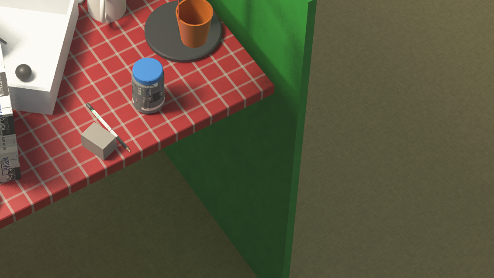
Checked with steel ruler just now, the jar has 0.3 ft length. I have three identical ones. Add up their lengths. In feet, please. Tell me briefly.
That comes to 0.9 ft.
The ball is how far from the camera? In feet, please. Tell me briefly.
The range from the camera to the ball is 8.6 ft.
